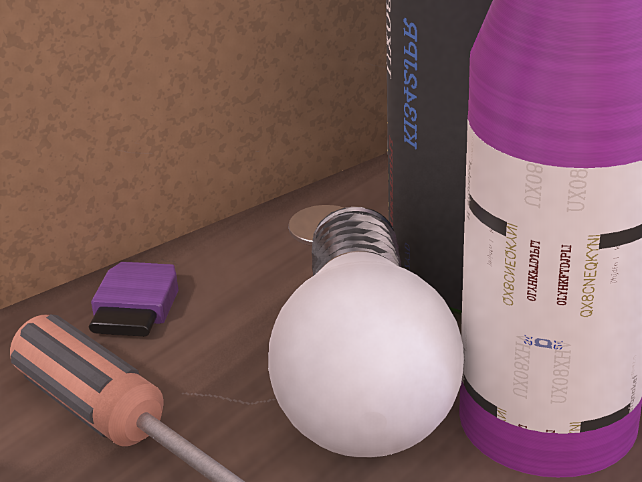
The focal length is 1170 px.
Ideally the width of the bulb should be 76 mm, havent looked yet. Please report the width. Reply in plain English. Looks like 48 mm.
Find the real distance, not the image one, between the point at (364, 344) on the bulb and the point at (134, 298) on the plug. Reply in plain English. Roughly 107 mm in a straight line.
